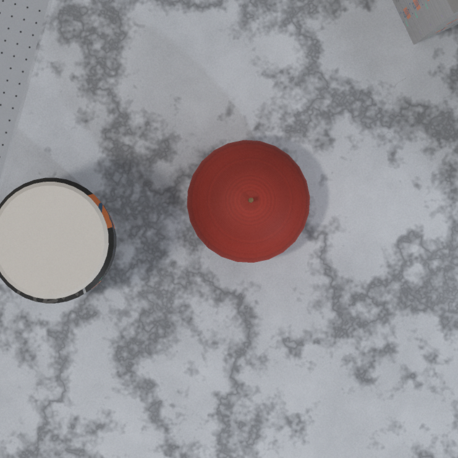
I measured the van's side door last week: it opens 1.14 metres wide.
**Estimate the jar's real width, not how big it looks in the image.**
0.07 metres

